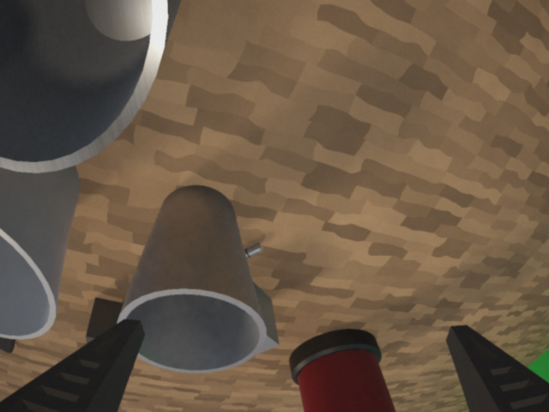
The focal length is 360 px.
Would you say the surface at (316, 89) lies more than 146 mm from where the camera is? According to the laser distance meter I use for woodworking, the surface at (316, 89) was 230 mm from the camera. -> yes
